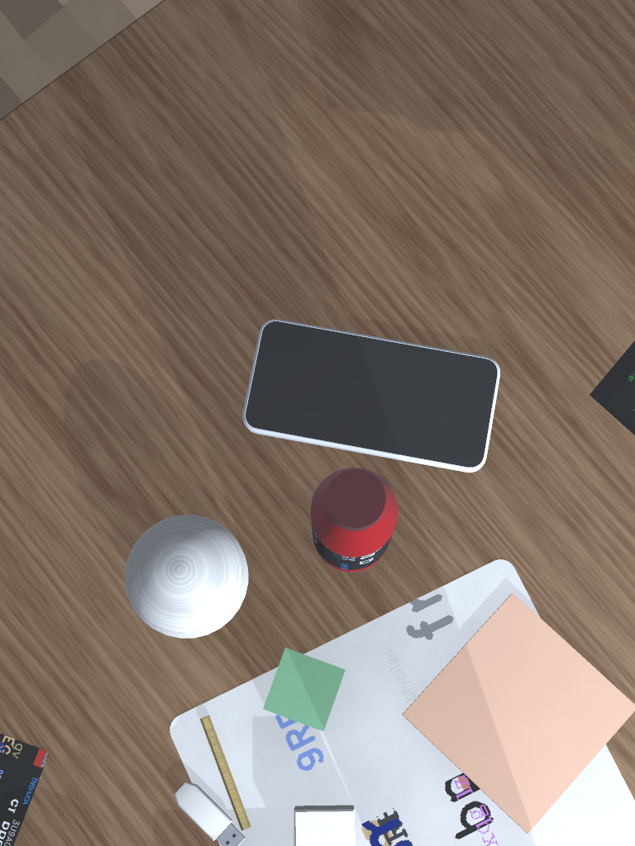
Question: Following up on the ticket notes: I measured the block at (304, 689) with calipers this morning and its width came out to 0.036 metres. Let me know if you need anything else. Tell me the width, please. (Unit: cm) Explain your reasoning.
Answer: Physical size ≈ 3.6 cm (from the question)
No estimate is needed, so the answer is 3.6 cm.
